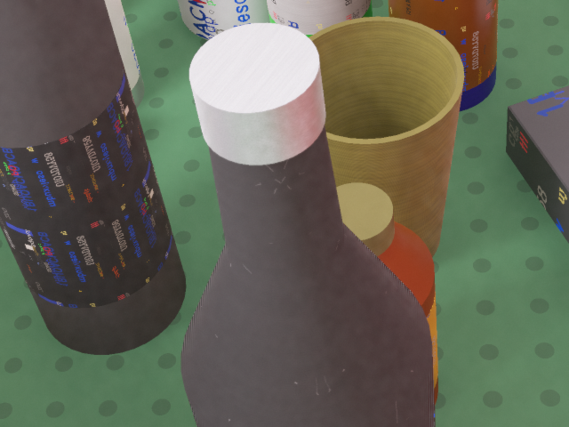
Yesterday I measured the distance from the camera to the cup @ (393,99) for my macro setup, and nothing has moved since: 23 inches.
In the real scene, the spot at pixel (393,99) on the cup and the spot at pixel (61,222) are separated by 6.9 inches, point to point.
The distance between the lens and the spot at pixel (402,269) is 18.5 inches.
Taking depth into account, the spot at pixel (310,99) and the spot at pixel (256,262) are 2.1 inches apart.
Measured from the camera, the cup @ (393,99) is 23 inches away.
